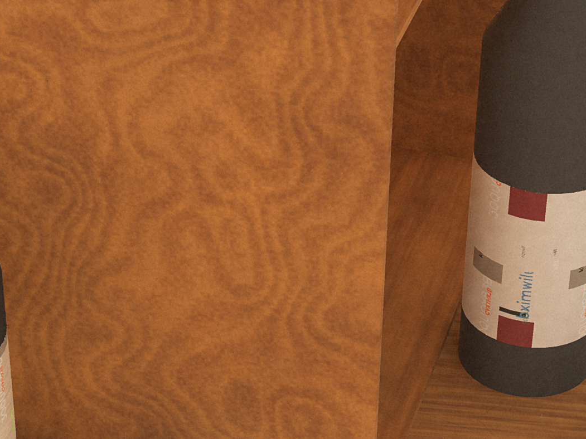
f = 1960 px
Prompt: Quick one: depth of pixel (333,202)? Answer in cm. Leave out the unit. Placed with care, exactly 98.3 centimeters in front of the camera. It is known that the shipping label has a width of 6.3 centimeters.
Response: 98.3

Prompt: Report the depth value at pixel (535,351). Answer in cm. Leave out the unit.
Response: 118.3

